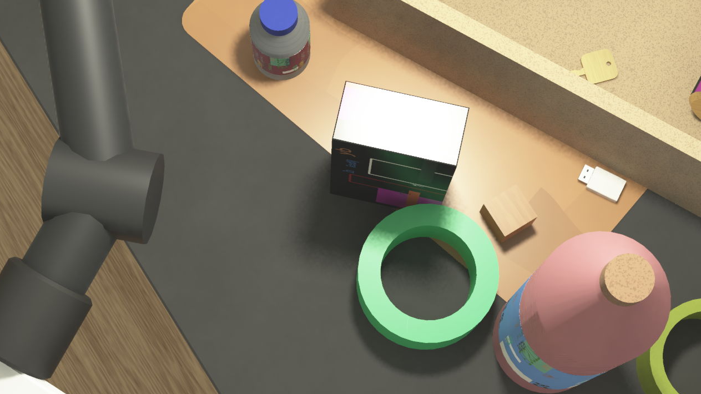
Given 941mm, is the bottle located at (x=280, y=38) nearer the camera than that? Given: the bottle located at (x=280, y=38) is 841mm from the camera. yes
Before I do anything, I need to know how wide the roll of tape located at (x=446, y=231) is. 84mm
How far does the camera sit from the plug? 882mm
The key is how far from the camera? 898mm
